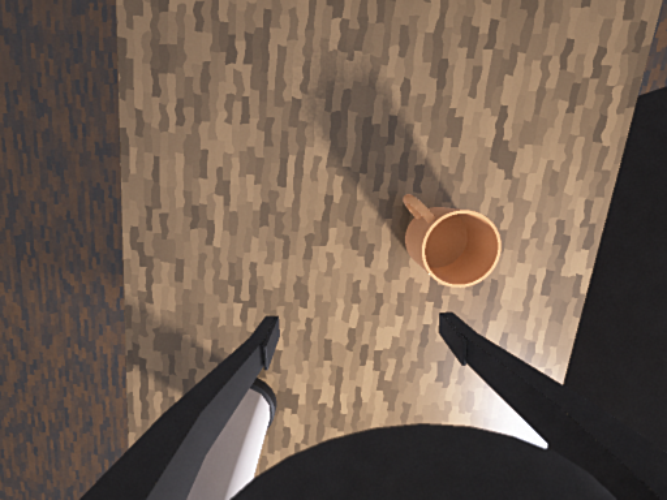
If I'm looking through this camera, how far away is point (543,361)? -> roughly 440 mm
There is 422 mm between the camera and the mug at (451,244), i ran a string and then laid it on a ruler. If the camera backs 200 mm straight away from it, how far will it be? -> 622 mm
